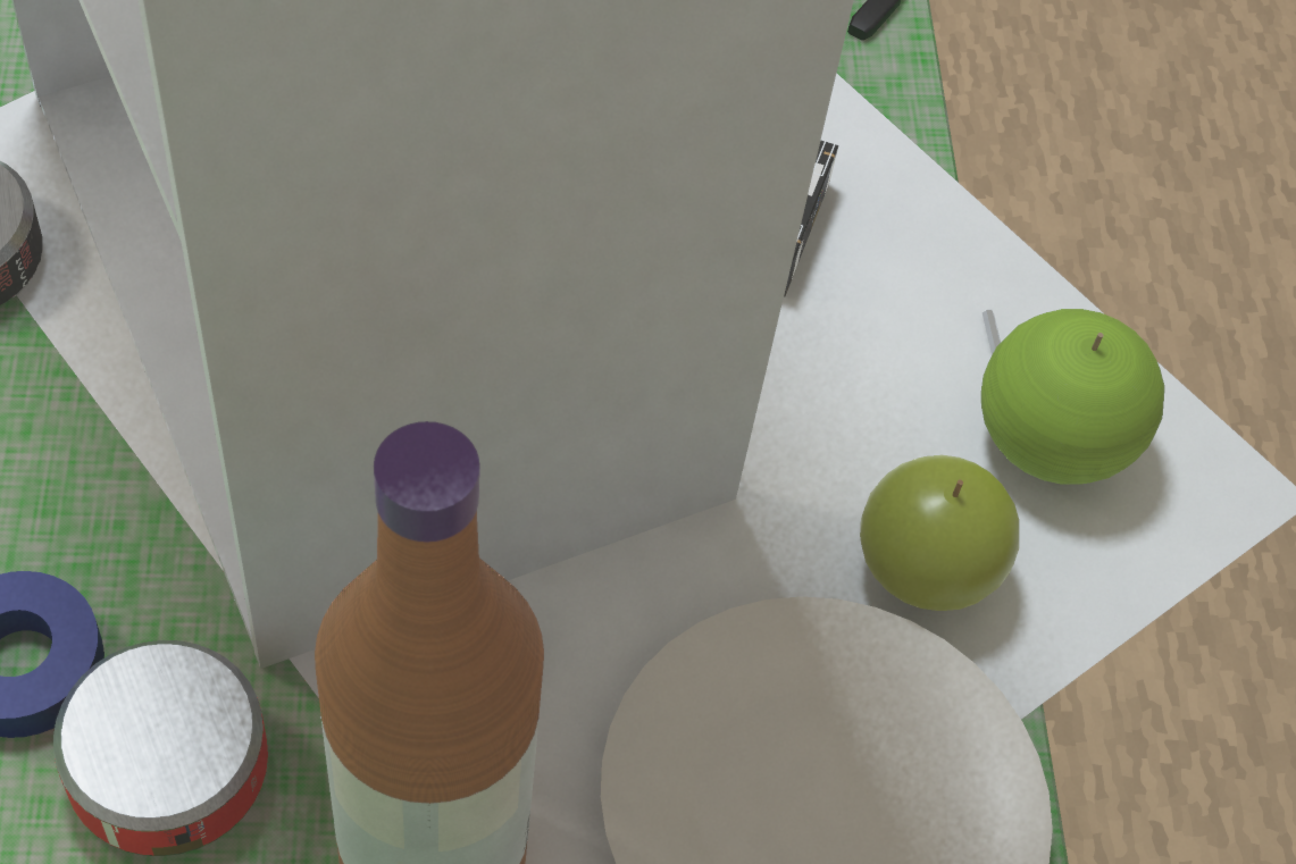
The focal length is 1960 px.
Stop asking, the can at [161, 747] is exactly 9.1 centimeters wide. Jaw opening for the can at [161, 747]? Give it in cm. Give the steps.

Physical size ≈ 9.1 cm (your figure)
There's nothing to calculate: the width is 9.1 cm.
